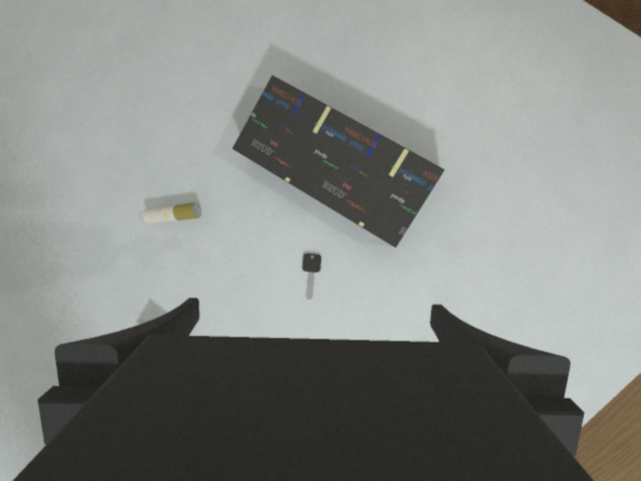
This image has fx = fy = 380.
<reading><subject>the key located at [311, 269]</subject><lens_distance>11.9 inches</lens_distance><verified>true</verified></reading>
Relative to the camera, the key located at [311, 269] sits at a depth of 11.9 inches.
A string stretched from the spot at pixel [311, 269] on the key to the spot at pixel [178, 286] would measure 4.8 inches.
